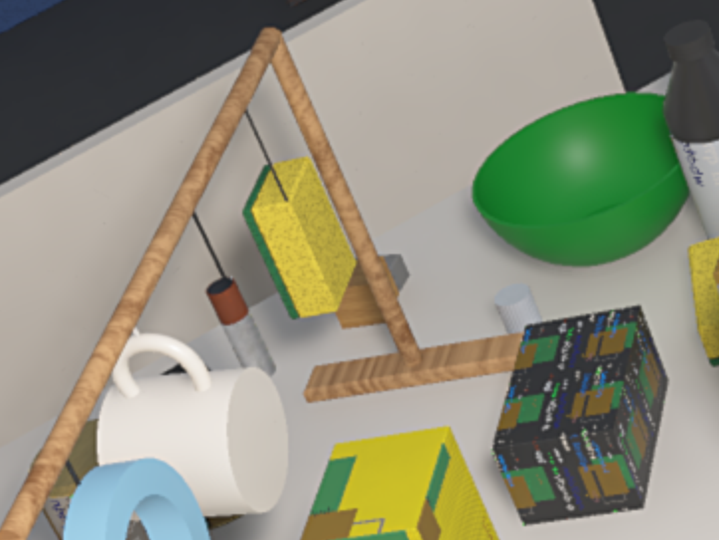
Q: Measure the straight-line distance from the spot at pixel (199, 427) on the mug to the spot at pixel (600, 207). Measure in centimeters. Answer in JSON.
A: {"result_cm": 53}
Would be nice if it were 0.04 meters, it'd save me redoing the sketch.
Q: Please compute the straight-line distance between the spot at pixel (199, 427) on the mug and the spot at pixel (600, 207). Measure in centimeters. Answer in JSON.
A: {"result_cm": 53}
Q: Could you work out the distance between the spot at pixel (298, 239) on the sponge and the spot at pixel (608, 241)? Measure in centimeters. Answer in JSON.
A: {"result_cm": 23.3}
